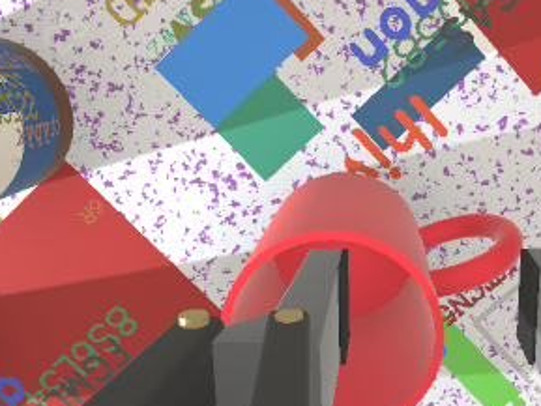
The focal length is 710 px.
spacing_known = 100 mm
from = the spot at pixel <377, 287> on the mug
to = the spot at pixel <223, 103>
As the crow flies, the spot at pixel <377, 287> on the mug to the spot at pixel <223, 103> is 100 mm.
